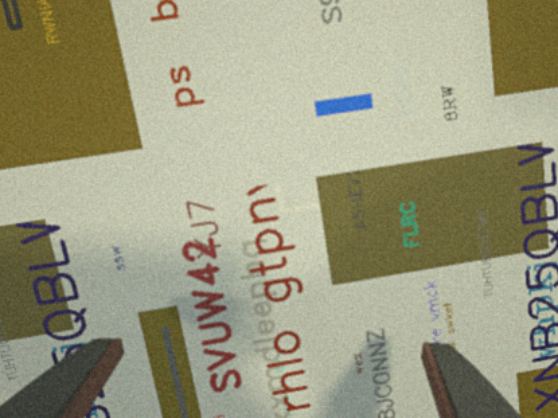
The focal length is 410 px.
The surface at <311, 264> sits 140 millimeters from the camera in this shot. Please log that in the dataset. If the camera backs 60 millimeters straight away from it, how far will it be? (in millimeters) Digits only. 200
